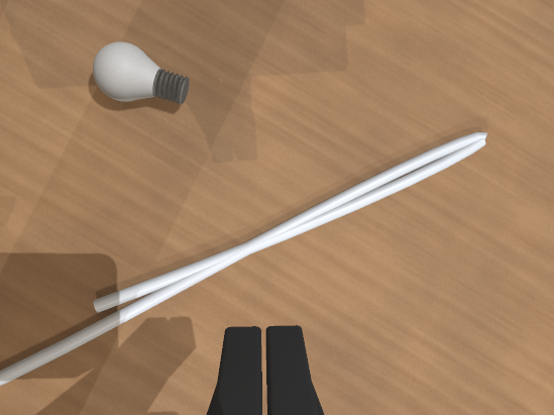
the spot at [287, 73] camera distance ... 189 millimeters
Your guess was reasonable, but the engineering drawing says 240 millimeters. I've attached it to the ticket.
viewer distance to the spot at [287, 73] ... 240 millimeters
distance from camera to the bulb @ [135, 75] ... 203 millimeters
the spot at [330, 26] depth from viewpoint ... 247 millimeters
